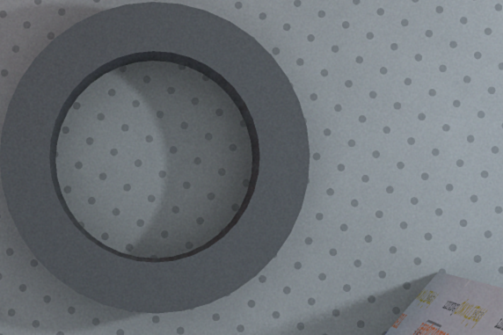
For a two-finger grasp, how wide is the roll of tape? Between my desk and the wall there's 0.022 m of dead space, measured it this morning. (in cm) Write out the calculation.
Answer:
Depth ≈ 67.0 cm
Edges: (45, 47), (264, 266)
Apparent size = √((264 - 45)² + (266 - 47)²) = 310 px
Focal length ≈ 1860 px
Real size = depth × apparent size / focal length = 67.0 × 310 / 1860 = 11.2 cm
